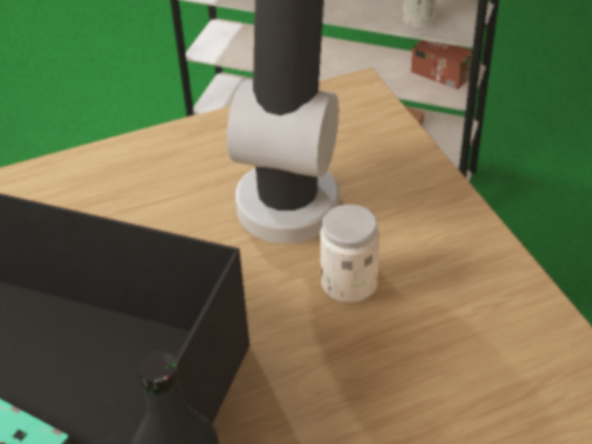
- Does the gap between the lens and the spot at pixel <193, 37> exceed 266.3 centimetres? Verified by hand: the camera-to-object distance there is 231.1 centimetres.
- No
